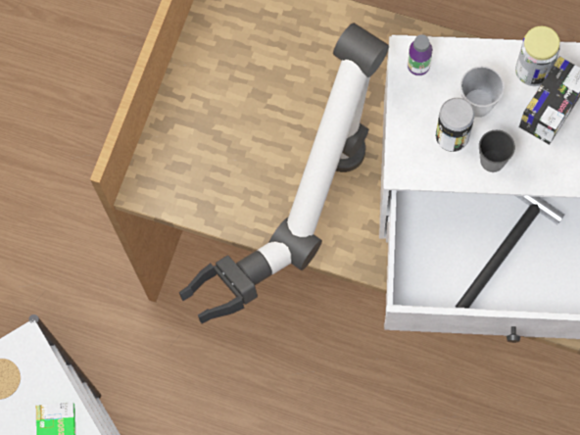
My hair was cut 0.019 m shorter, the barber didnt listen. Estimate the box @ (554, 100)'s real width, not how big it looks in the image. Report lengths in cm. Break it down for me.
Depth ≈ 272.9 cm
Endpoints: (538, 90), (570, 110)
Span in the image = √((570 - 538)² + (110 - 90)²) = 38 px
Focal length ≈ 1460 px
True span = depth · span in the image / focal length = 272.9 · 38 / 1460 = 7.1 cm
